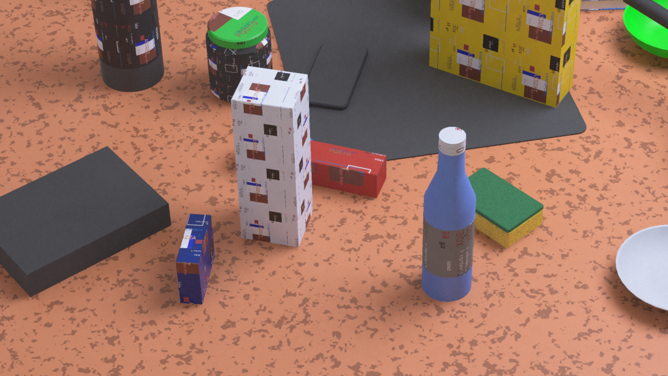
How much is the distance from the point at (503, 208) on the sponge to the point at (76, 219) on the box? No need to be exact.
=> about 0.5m
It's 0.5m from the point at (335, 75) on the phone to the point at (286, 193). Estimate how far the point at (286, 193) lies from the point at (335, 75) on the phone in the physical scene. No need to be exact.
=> 0.5m
